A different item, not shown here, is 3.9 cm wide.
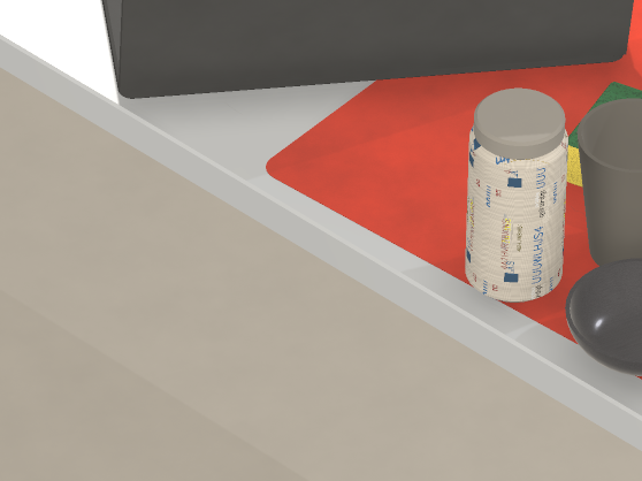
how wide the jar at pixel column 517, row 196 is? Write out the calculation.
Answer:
Distance from the camera: about 441.7 cm
Endpoints: (467, 193), (565, 197)
Span in the image = sqrt((565 - 467)^2 + (197 - 193)^2) = 98 px
Focal length: about 6730 px
Actual span = distance from the camera * span in the image / focal length = 441.7 * 98 / 6730 = 6.4 cm
